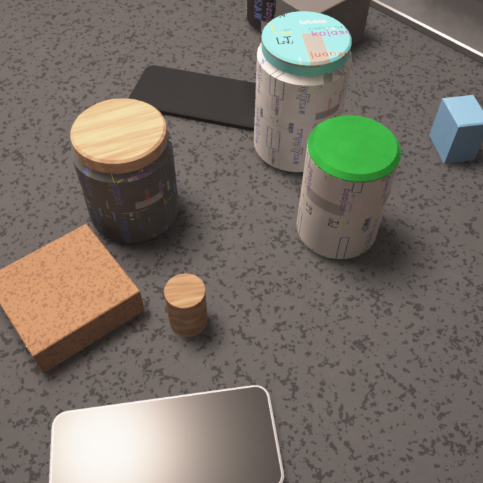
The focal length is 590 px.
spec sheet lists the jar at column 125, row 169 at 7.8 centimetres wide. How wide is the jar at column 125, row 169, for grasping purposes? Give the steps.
Real size ≈ 7.8 cm (from the question)
No estimate is needed, so the answer is 7.8 cm.
